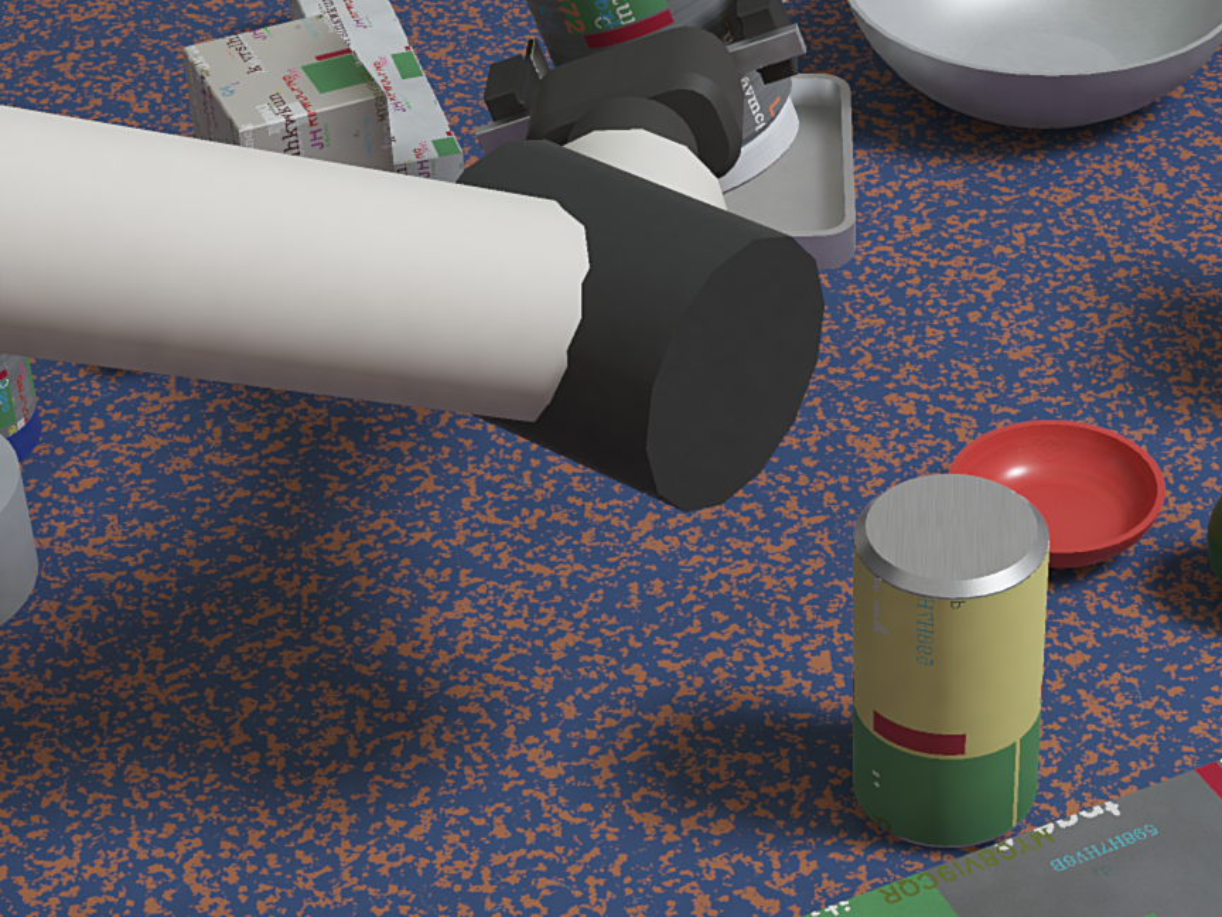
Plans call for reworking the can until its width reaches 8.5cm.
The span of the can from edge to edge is 6.5cm.
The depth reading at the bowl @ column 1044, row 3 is 157.5cm.
